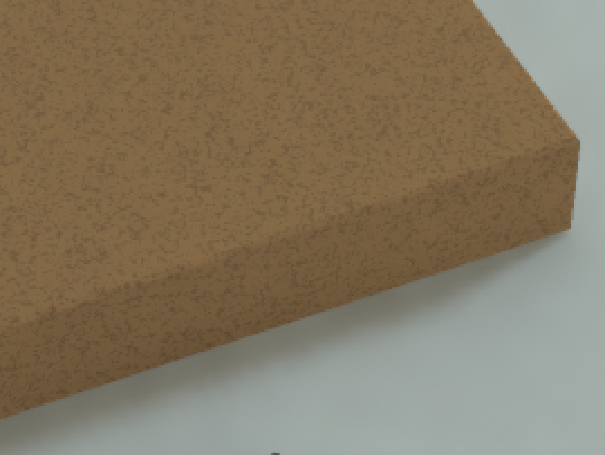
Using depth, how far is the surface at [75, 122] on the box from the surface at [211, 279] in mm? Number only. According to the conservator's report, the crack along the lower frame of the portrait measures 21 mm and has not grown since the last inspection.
43
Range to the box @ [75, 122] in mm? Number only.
629
